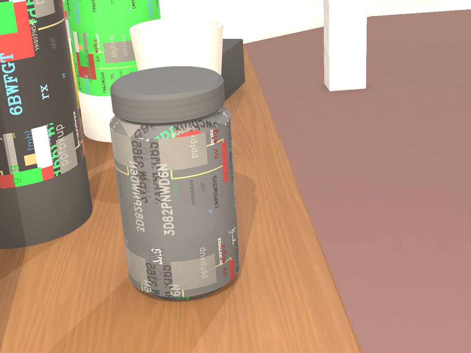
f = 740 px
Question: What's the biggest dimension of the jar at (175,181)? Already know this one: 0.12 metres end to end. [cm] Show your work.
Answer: True size ≈ 12.0 cm (from the question)
Answer: 12.0 cm
